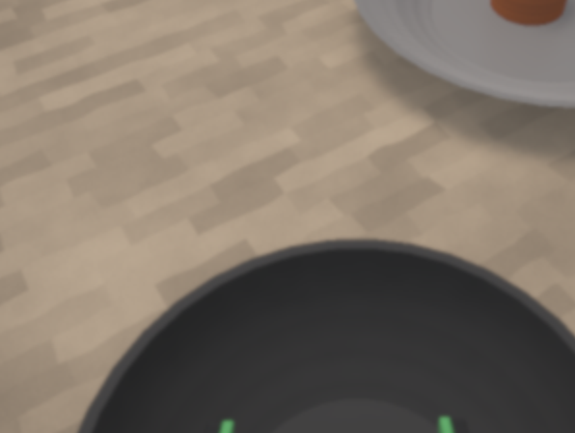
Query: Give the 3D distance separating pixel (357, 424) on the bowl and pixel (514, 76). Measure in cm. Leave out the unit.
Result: 15.1
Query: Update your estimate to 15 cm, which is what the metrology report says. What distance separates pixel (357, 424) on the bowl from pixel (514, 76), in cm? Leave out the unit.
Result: 15
